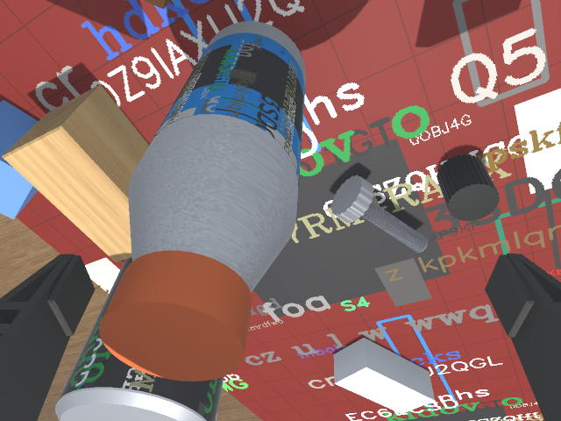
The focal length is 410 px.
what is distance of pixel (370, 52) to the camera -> approx. 177 mm
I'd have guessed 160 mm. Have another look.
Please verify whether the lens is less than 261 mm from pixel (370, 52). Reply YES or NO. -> YES
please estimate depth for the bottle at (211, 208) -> approx. 93 mm
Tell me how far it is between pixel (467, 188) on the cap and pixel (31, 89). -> approx. 214 mm
